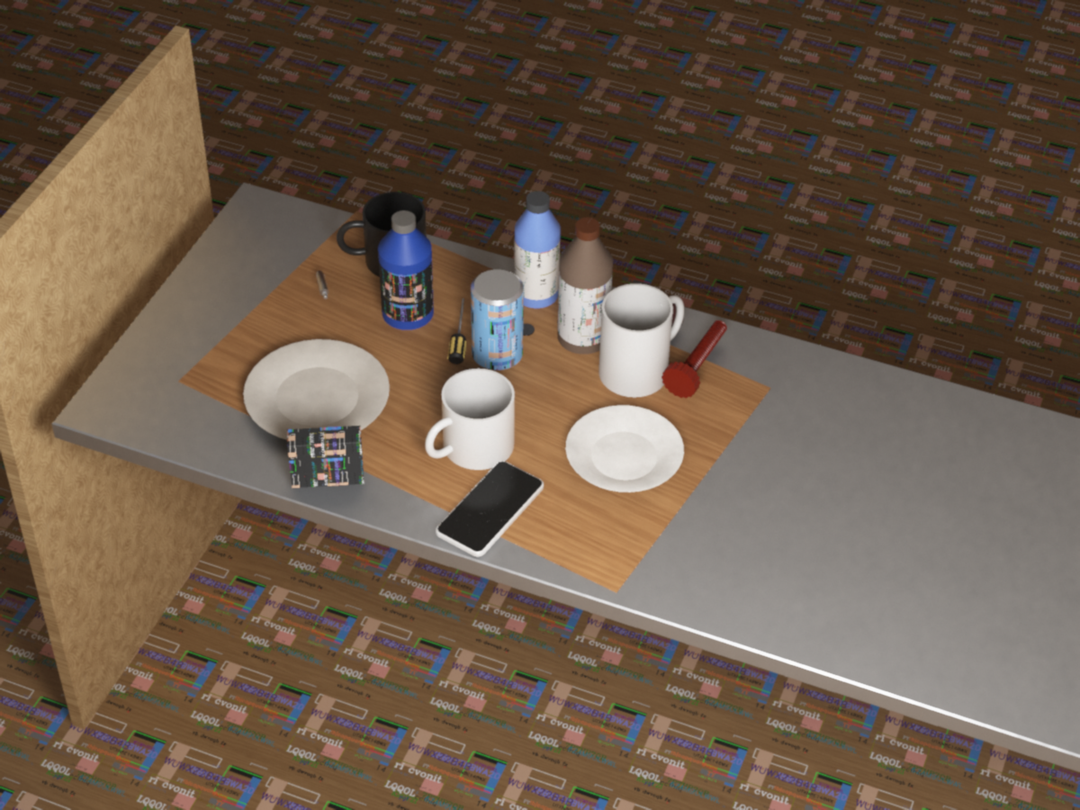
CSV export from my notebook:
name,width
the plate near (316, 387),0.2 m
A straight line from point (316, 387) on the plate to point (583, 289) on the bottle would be 0.4 m long.
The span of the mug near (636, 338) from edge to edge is 0.1 m.
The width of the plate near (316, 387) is 0.2 m.
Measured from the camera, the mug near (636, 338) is 2.8 m away.
